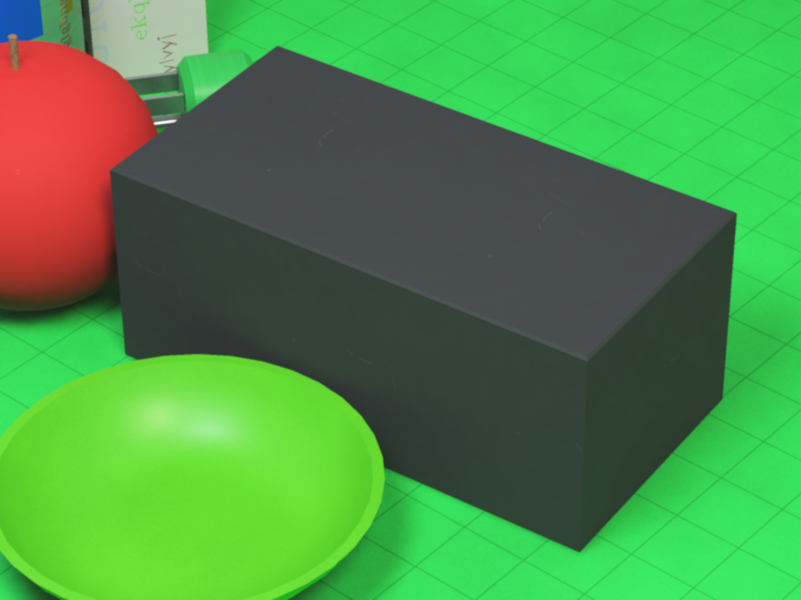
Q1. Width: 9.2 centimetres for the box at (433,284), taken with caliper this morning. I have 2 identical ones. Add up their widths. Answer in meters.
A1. 0.184 m.

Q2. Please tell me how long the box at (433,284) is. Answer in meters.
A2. ~0.177 m.

